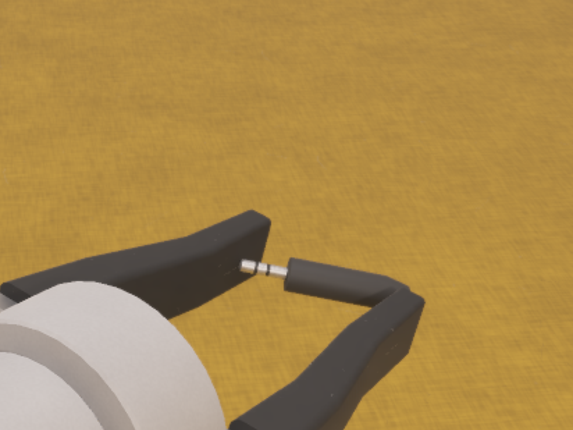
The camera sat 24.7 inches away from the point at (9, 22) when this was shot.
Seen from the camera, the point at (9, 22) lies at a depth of 24.7 inches.
